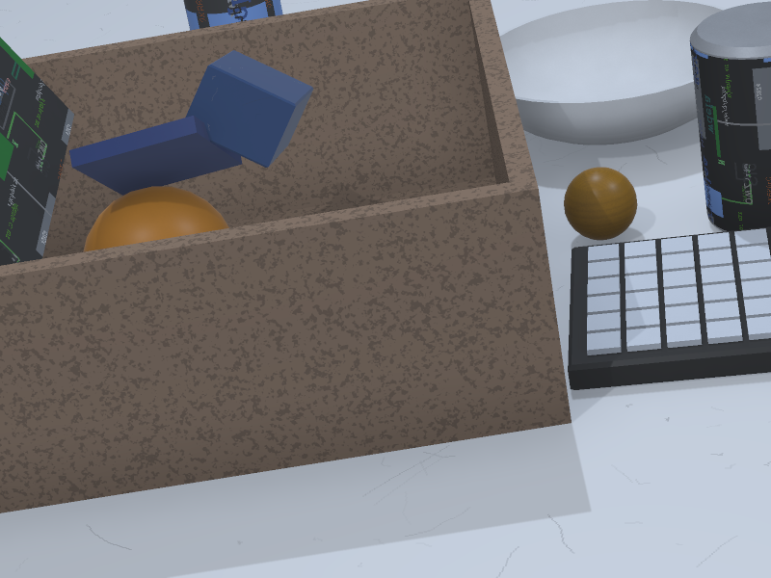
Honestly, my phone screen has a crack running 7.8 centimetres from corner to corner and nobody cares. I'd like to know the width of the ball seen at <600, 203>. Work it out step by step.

Distance ~ 105.1 cm
Edge pixels: (564, 203), (636, 203)
Span in pixels = 636 - 564 = 72 px
Focal length ~ 1950 px
True span = distance * span in pixels / focal length = 105.1 * 72 / 1950 = 3.9 cm
